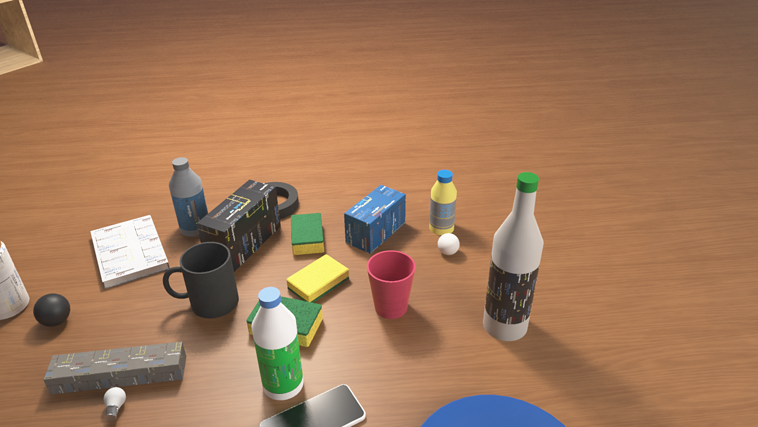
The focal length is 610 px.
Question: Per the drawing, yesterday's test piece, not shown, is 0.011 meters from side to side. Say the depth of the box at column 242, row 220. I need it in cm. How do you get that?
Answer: True span ≈ 11.7 cm
Edge pixels: (224, 200), (264, 241)
Apparent span = √((264 − 224)² + (241 − 200)²) = 57 px
Depth = focal length × true span / apparent span = 610 × 11.7 / 57 = 125.2 cm
